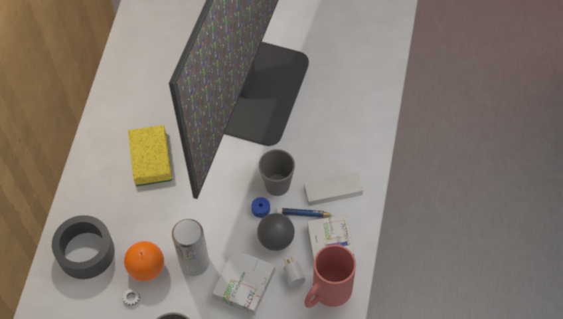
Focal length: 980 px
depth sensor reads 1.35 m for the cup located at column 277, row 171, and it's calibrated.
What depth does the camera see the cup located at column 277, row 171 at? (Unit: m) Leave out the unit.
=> 1.35
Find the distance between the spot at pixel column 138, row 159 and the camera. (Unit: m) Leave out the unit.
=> 1.35
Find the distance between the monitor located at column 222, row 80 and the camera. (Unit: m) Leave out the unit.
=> 1.21
